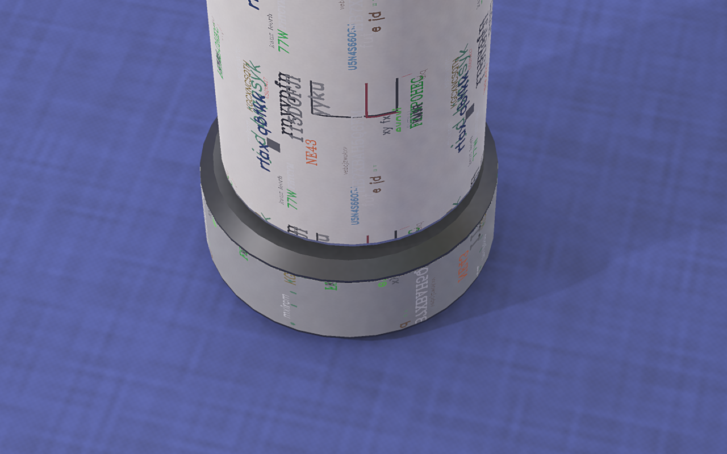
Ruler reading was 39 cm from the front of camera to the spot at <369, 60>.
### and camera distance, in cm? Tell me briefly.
Using the given value, 39 cm.

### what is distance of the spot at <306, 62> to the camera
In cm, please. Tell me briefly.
39 cm from the camera.

